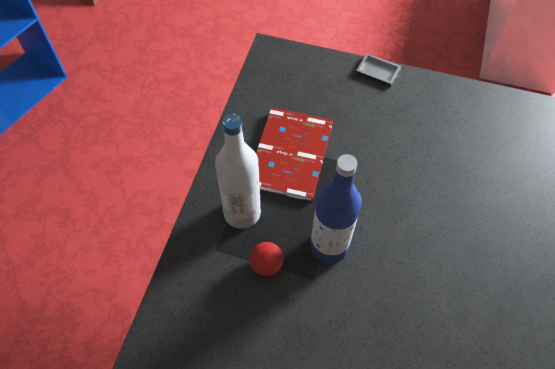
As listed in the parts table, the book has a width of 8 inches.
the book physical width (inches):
8
